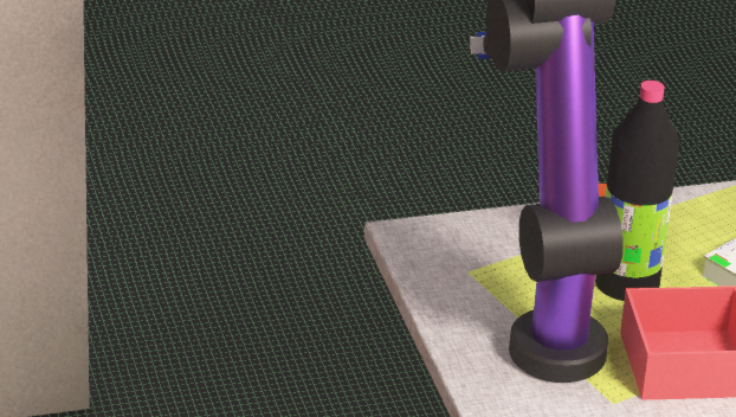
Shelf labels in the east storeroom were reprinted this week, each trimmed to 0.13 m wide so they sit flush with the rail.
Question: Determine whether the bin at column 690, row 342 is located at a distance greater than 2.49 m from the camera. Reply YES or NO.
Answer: YES.

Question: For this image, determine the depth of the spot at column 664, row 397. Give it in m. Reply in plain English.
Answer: Its depth is about 3.15 m.

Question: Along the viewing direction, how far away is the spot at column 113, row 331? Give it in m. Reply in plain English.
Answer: About 4.48 m from the camera.

